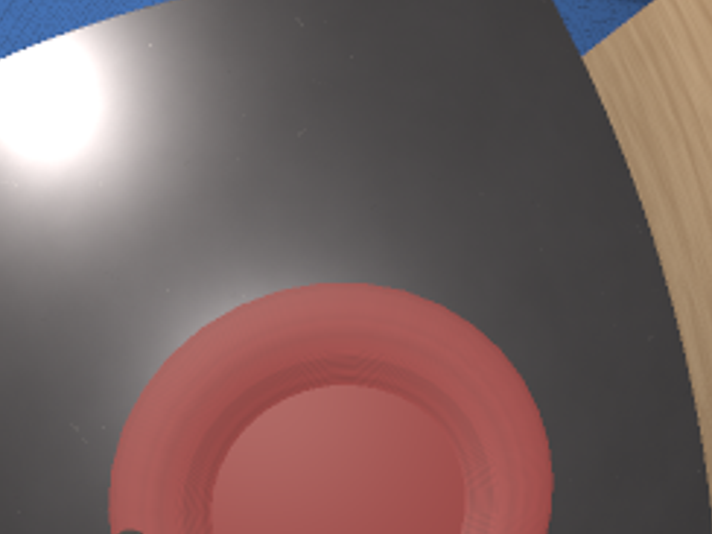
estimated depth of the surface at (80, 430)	23.2 centimetres
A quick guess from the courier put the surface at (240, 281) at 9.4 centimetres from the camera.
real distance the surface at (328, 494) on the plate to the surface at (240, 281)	12 centimetres
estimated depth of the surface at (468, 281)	29.2 centimetres
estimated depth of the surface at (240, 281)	26.3 centimetres
